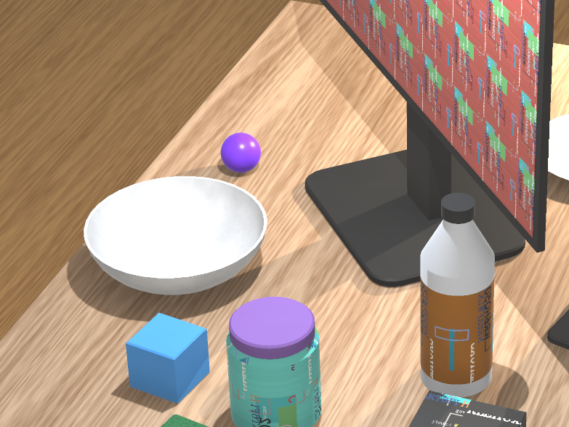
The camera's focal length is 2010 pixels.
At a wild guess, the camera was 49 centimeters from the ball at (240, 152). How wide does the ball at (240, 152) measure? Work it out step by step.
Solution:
Depth ≈ 212.1 cm
Edges: (226, 166), (254, 138)
Apparent size = √((254 − 226)² + (166 − 138)²) = 40 px
True size = depth × apparent size ÷ focal length = 212.1 × 40 ÷ 2010 = 4.2 cm
